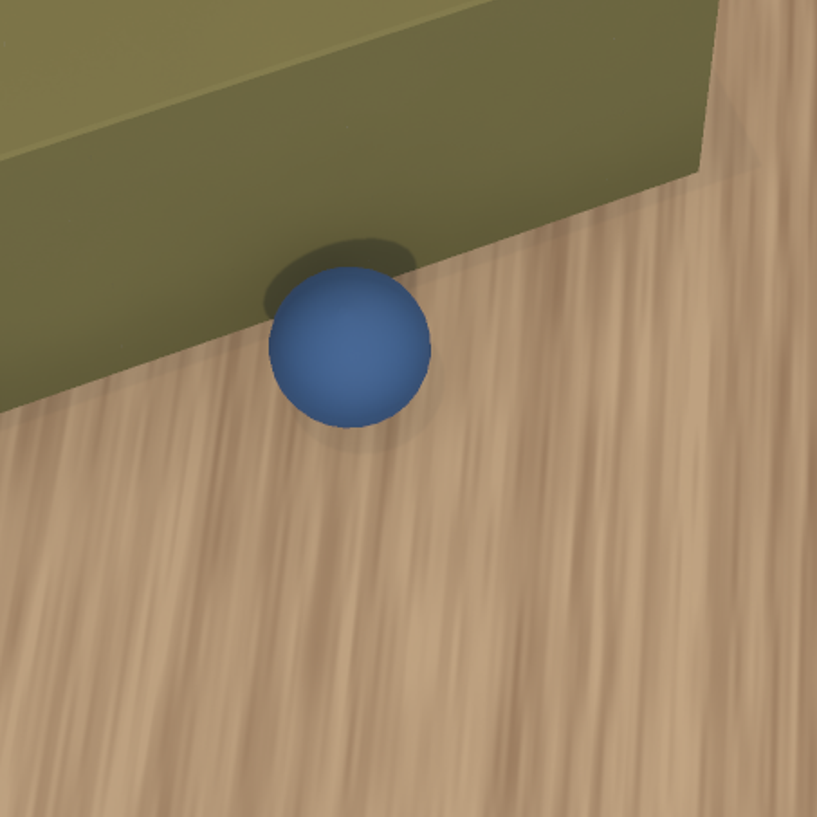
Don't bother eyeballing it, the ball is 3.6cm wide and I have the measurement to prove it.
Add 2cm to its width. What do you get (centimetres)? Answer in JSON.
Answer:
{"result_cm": 5.6}
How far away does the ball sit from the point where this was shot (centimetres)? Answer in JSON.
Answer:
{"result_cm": 48.7}
